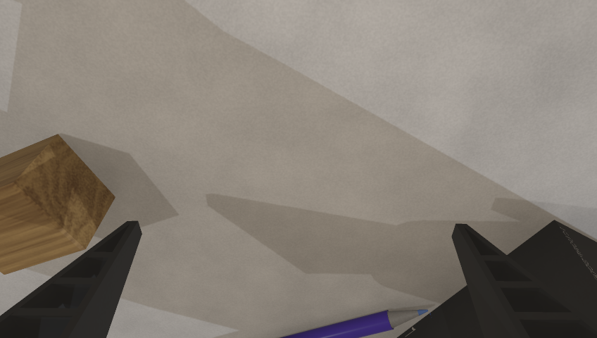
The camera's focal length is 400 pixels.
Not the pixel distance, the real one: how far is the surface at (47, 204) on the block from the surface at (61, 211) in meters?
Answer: 0.005 m
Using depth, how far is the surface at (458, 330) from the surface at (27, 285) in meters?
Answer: 0.205 m
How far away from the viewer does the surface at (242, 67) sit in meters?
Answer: 0.126 m
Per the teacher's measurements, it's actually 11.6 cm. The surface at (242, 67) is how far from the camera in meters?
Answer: 0.116 m
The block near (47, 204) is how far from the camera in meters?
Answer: 0.118 m
